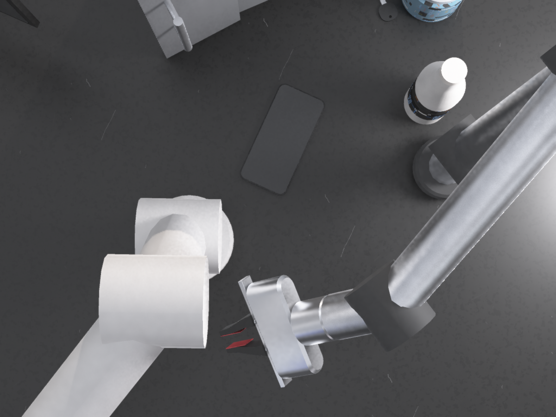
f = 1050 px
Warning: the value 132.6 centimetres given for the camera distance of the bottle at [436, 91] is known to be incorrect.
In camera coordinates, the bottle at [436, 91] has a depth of 127.4 centimetres.
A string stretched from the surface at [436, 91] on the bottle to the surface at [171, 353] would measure 50.1 centimetres.
